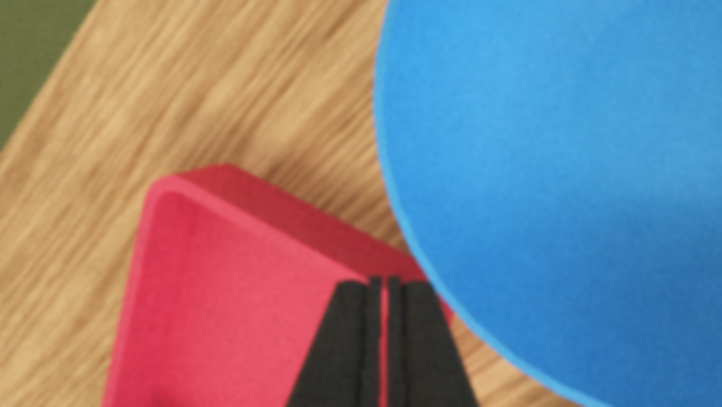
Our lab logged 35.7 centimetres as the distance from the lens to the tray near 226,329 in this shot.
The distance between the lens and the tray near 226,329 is 35.7 centimetres.
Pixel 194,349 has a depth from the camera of 37.3 centimetres.
